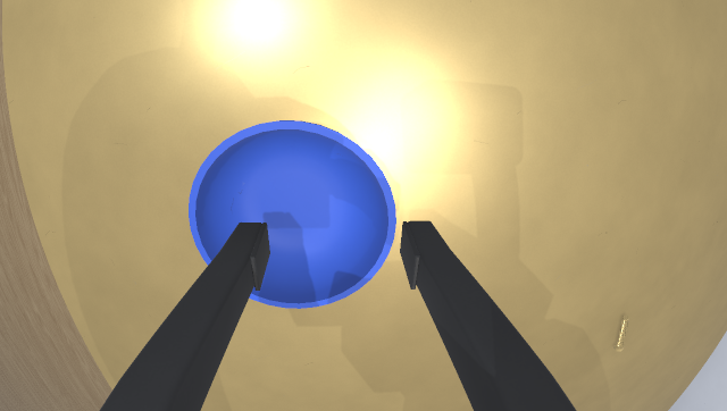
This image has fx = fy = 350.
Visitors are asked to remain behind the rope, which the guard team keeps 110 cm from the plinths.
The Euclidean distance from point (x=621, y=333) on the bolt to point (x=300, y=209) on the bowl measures 27.2 cm.
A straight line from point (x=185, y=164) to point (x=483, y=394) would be 14.3 cm long.
